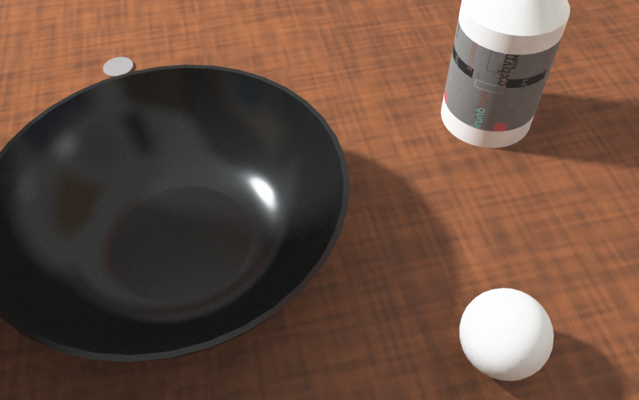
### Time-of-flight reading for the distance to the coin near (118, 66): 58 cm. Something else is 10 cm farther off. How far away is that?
68 cm

